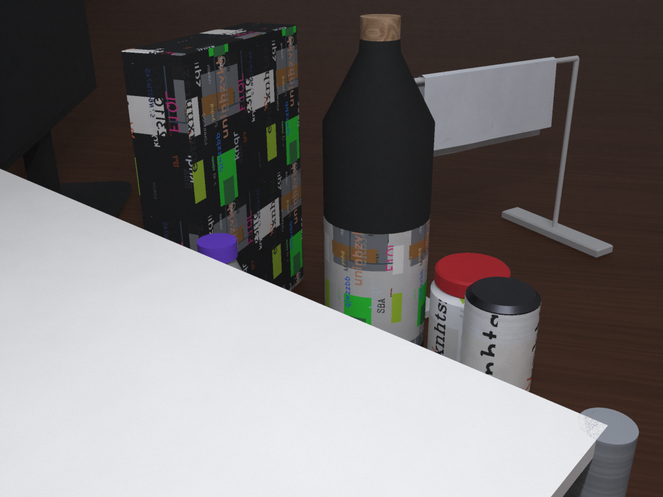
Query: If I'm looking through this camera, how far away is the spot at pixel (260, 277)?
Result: 71.1 centimetres, roughly.
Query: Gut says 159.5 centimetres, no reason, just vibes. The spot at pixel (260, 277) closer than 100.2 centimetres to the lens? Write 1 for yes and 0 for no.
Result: 1
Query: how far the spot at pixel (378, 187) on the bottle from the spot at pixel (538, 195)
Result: roughly 61.1 centimetres
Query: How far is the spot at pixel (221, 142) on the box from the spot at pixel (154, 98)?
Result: The distance is about 7.2 centimetres.
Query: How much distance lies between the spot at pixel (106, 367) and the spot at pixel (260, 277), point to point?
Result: Roughly 46.4 centimetres.
